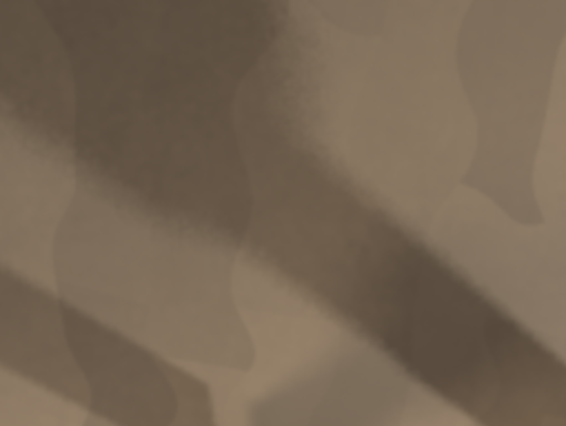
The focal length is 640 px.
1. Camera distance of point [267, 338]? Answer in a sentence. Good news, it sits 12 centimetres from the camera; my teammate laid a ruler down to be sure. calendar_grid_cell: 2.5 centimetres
That's 12 centimetres.
